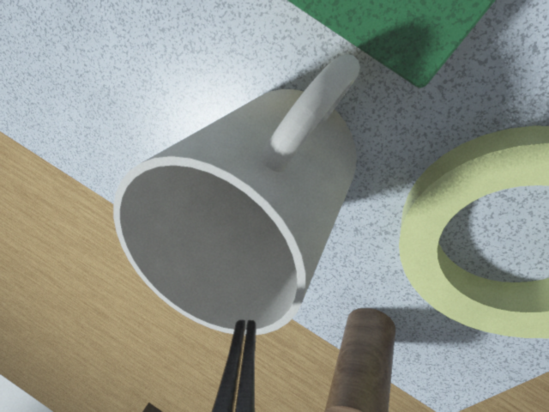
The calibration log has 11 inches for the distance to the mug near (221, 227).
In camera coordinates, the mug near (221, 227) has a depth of 11 inches.
